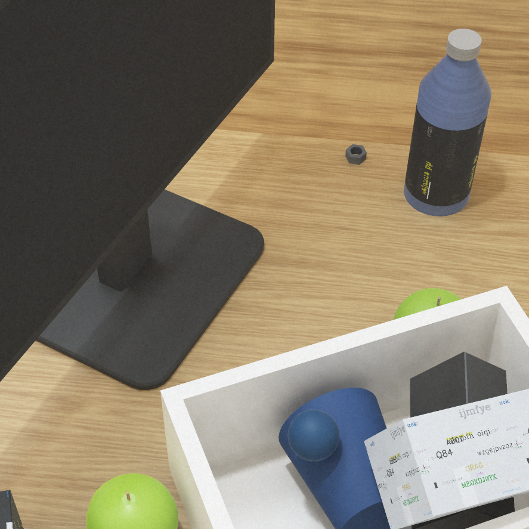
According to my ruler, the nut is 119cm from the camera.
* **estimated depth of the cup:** 86.3cm.
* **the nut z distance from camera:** 119cm.
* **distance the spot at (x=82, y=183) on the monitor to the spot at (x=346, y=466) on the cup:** 30.6cm.
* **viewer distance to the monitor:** 89.6cm.
